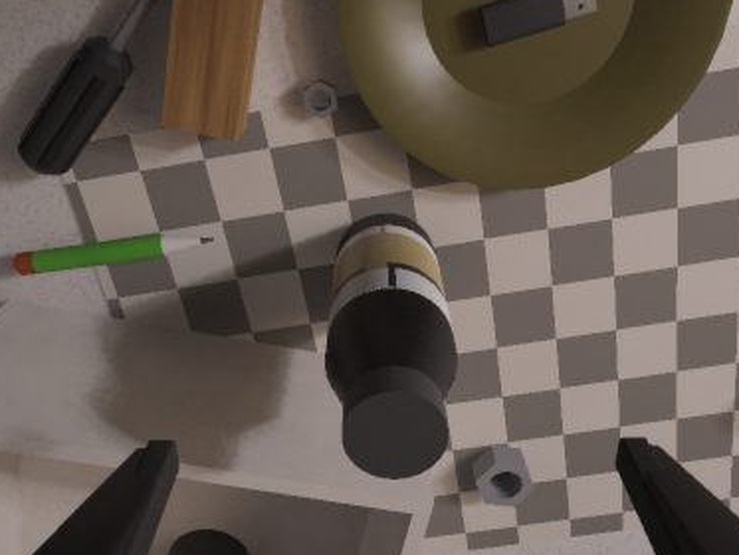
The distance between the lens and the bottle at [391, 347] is 21 centimetres.
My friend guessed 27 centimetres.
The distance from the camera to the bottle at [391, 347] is 21 centimetres.
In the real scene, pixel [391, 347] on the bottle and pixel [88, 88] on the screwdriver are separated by 15 centimetres, point to point.
